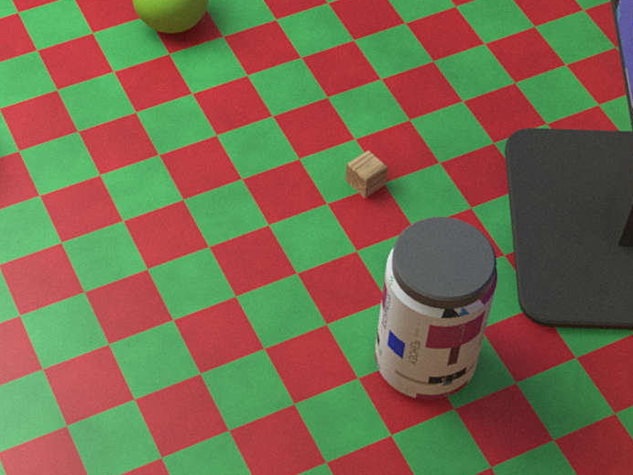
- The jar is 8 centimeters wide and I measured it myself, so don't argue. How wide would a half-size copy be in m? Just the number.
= 0.04
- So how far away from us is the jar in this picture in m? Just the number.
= 0.993
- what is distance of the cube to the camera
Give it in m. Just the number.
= 1.205
